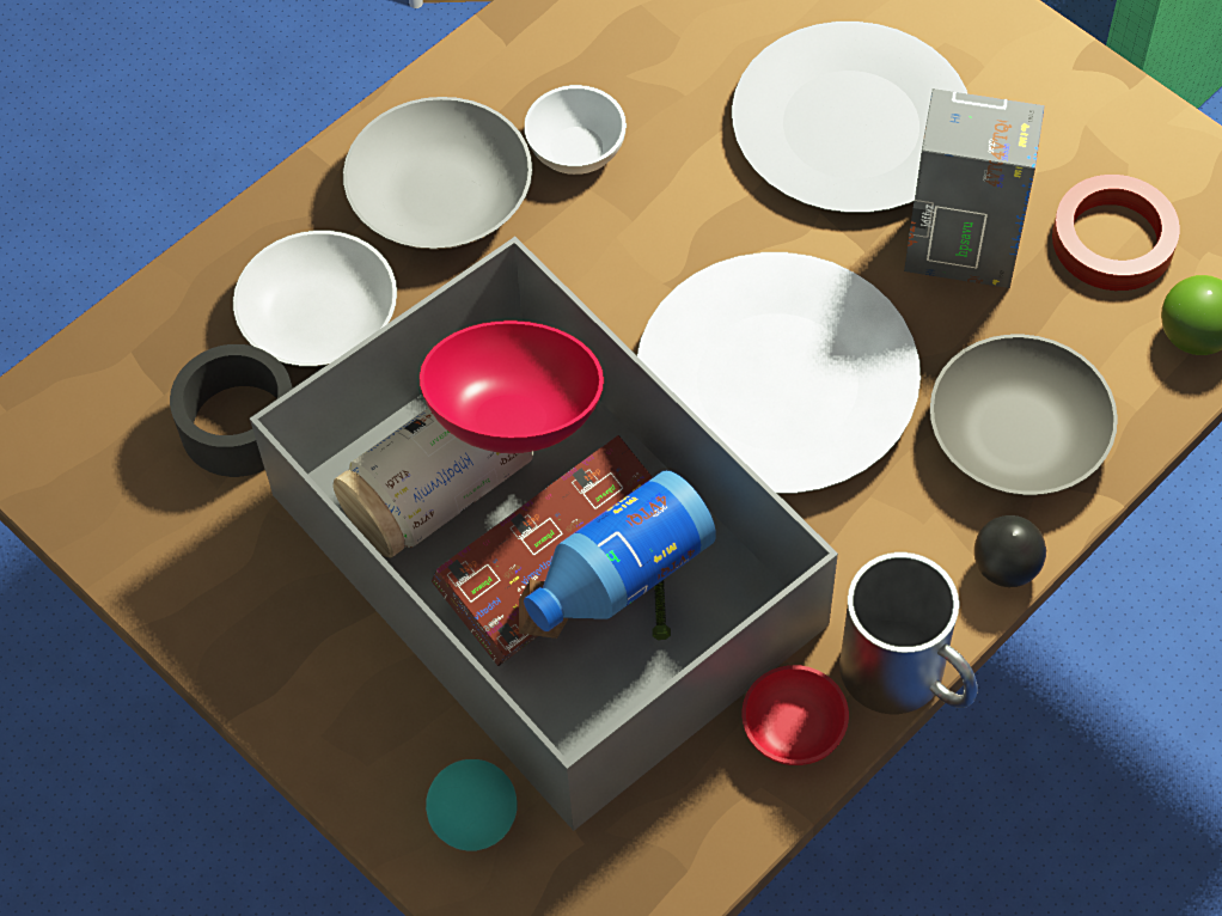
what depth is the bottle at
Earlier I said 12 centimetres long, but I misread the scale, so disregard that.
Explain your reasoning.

Actual size ≈ 15.5 cm
Endpoints: (531, 618), (700, 498)
Apparent size = √((700 − 531)² + (618 − 498)²) = 207 px
Focal length ≈ 2380 px
Depth = focal length × actual size ÷ apparent size = 2380 × 15.5 ÷ 207 = 178.2 cm
